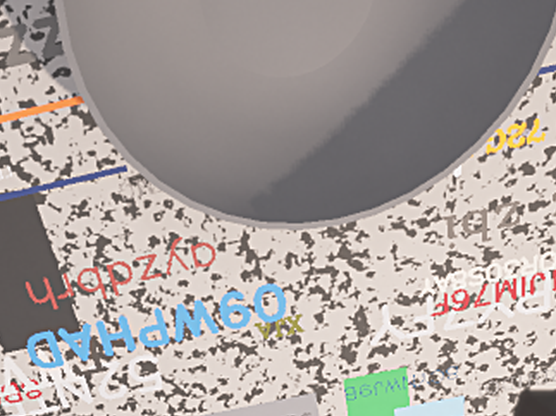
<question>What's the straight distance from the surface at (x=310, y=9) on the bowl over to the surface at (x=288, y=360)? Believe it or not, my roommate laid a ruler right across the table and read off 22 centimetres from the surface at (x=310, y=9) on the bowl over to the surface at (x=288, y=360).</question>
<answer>22 centimetres</answer>
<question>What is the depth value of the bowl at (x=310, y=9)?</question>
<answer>about 32.7 centimetres</answer>
